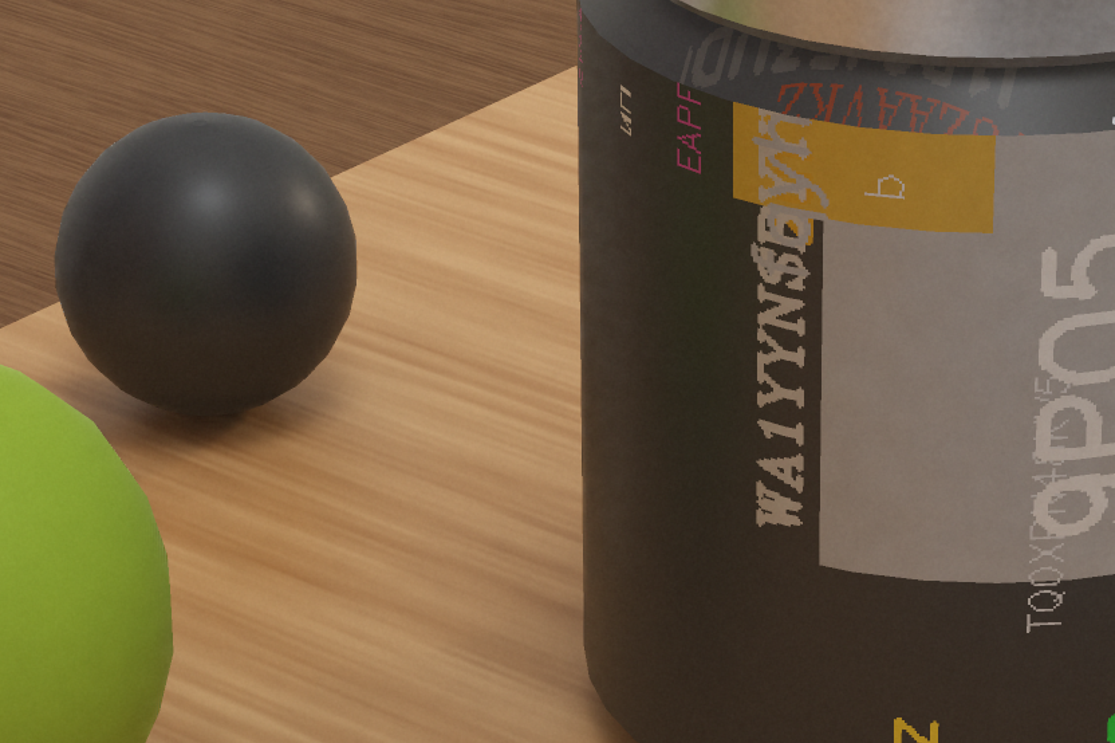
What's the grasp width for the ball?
1.5in

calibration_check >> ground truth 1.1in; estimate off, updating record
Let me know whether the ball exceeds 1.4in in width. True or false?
false

